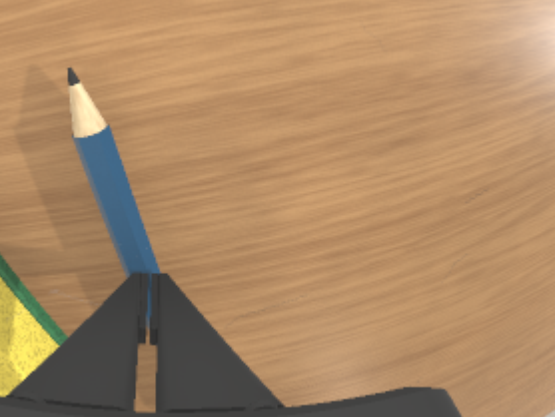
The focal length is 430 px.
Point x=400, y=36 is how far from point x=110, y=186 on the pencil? about 8.3 centimetres
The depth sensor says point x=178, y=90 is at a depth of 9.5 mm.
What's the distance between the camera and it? Roughly 9.5 centimetres. The 9.5 mm figure must have the wrong number or unit.
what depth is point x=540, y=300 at about 19.4 centimetres
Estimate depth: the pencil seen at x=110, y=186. about 9.3 centimetres
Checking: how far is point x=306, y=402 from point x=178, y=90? about 14.1 centimetres
